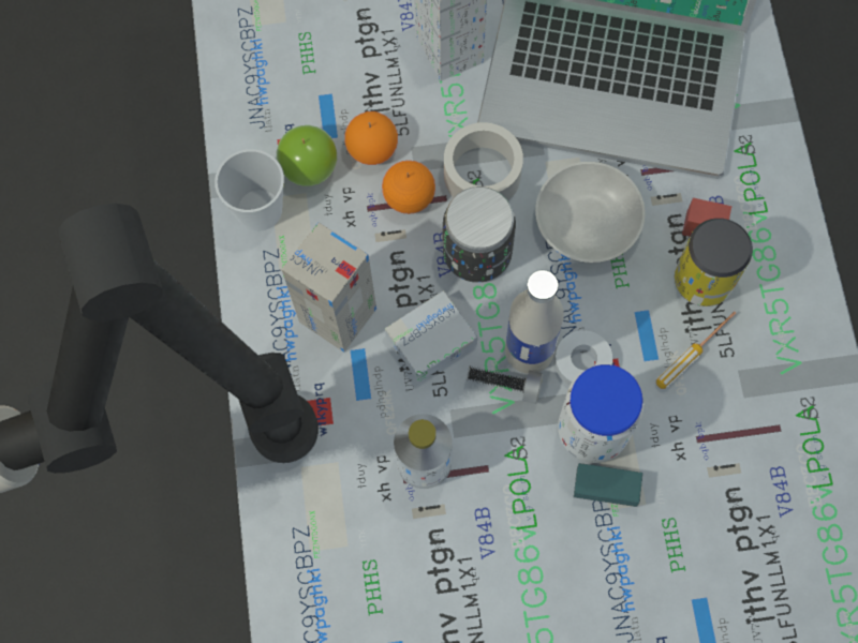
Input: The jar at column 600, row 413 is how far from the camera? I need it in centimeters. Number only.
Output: 143
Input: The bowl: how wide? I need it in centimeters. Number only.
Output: 13
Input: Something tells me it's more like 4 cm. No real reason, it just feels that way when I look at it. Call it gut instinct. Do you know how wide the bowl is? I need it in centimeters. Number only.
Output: 13
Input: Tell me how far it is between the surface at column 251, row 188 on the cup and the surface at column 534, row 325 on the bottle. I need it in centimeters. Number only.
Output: 44
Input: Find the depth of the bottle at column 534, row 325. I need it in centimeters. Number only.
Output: 144
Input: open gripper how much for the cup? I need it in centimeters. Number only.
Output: 10
